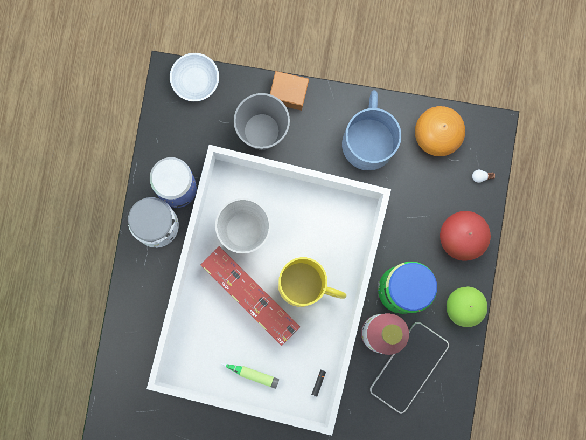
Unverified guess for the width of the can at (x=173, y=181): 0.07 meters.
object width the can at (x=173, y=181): 0.06 meters
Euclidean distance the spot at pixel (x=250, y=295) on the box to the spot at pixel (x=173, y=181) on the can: 0.23 meters
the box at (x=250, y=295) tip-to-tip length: 0.18 meters
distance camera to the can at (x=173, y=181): 1.58 meters
